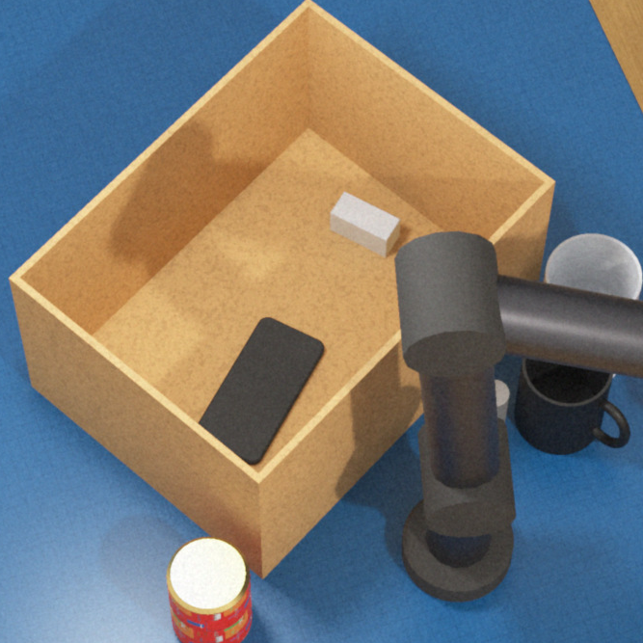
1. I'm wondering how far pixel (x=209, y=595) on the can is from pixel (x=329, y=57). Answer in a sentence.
Measured point to point, pixel (x=209, y=595) on the can and pixel (x=329, y=57) are 0.54 meters apart.
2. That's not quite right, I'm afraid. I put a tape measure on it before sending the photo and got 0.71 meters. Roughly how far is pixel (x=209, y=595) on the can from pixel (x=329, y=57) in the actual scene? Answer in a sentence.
A string stretched from pixel (x=209, y=595) on the can to pixel (x=329, y=57) would measure 0.71 meters.
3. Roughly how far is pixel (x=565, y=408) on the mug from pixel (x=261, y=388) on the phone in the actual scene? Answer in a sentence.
The straight-line distance between pixel (x=565, y=408) on the mug and pixel (x=261, y=388) on the phone is 0.39 meters.
